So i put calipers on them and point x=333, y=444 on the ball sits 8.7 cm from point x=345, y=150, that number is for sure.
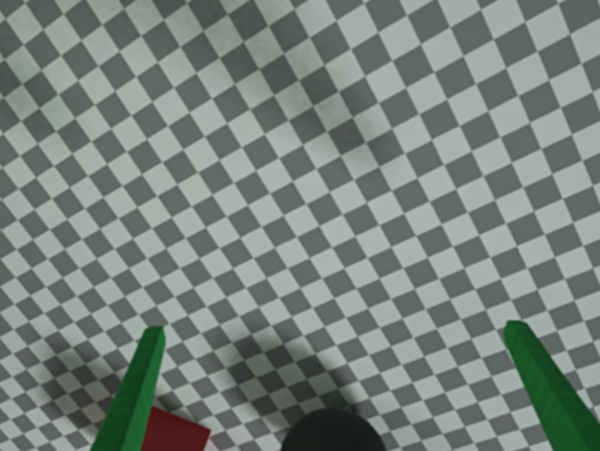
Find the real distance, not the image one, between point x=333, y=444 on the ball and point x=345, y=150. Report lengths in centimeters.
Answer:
It's 8.7 cm, as stated.
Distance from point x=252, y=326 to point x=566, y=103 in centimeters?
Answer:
I get 11.3 cm.
